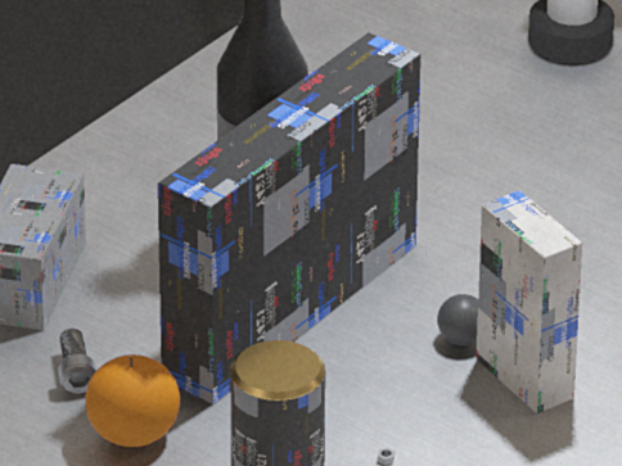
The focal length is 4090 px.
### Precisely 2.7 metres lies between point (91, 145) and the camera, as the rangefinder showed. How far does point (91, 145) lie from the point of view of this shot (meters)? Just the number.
2.7

